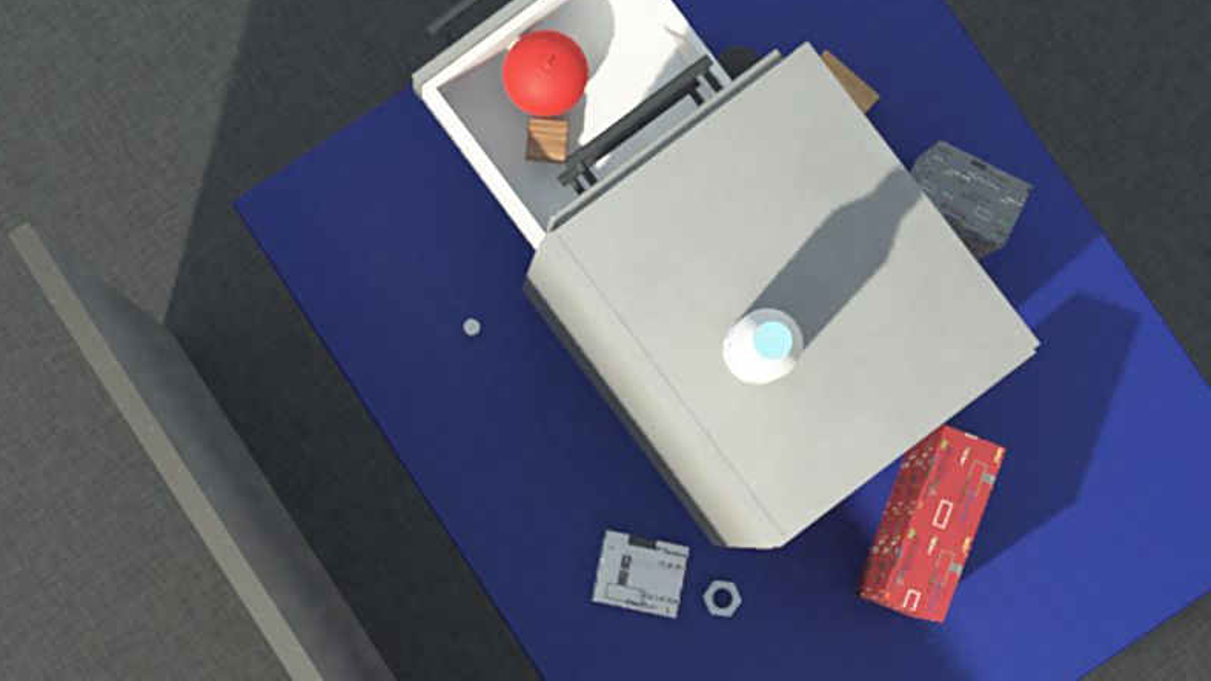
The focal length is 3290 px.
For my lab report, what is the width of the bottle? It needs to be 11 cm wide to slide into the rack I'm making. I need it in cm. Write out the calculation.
Depth ≈ 260.7 cm
Opposite edges: (747, 315), (778, 377)
Size in pixels = √((778 − 747)² + (377 − 315)²) = 69 px
Physical size = depth × size in pixels / focal length = 260.7 × 69 / 3290 = 5.5 cm
